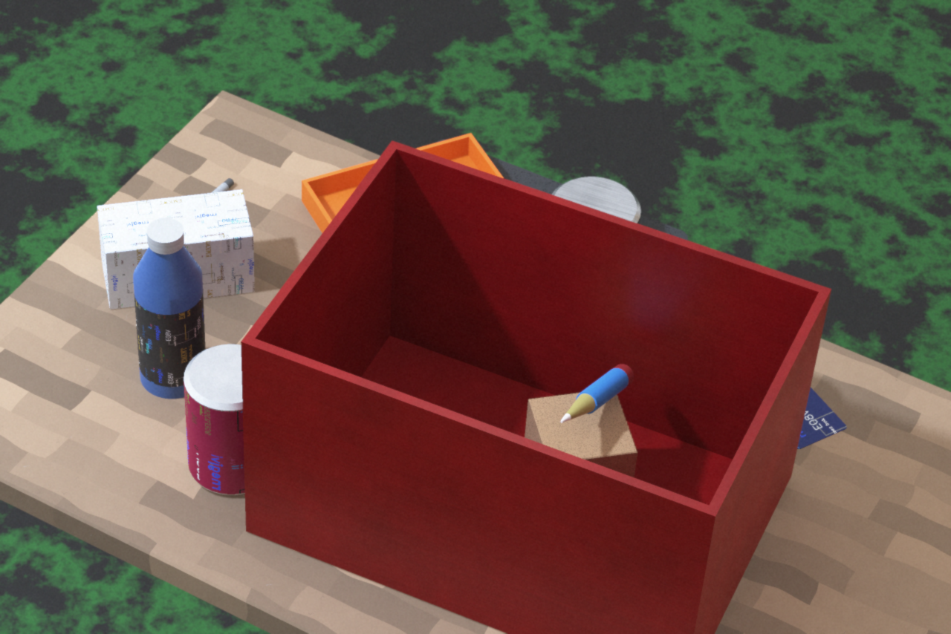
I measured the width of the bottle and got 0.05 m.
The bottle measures 0.05 m across.
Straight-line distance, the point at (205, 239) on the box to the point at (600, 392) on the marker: 0.36 m.
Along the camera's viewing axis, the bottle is 1.79 m out.
